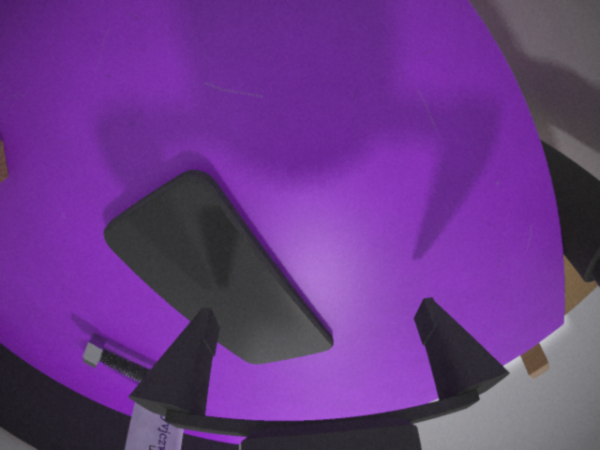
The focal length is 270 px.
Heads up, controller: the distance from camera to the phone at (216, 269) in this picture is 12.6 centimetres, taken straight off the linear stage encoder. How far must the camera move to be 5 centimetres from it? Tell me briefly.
That comes to 7.6 centimetres.

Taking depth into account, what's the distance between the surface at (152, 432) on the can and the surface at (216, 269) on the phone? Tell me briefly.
Straight line: 28.7 centimetres.

